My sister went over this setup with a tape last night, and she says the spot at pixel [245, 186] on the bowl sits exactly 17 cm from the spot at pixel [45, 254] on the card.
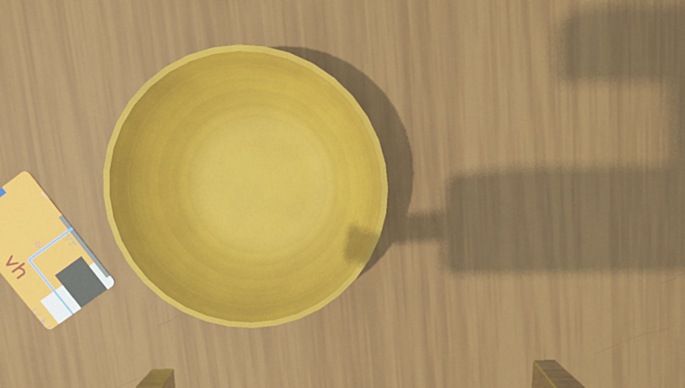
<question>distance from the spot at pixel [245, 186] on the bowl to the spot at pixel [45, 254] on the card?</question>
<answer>17 cm.</answer>
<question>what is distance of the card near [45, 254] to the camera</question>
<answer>35 cm.</answer>
